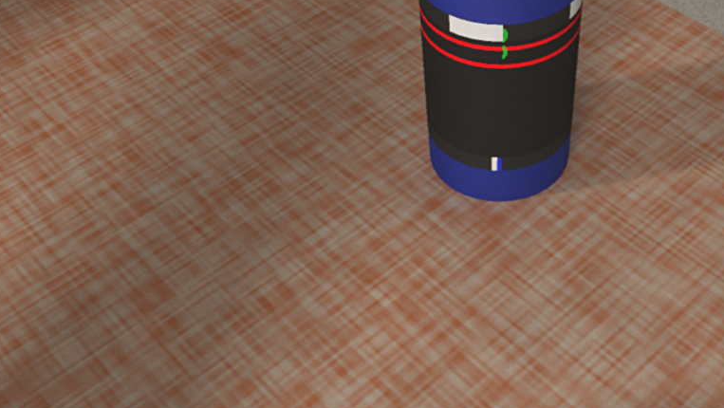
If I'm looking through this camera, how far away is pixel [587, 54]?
0.354 m
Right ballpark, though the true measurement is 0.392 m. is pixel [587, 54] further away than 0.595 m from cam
No
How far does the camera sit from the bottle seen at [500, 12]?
0.278 m
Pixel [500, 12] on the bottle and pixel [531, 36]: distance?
0.014 m
